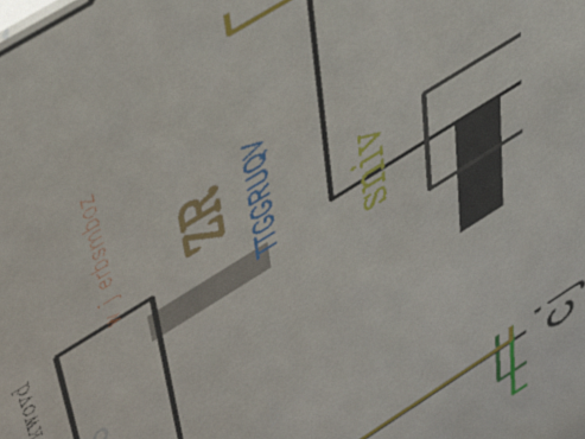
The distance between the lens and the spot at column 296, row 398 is 39 cm.
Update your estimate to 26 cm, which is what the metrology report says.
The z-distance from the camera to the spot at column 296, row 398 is 26 cm.
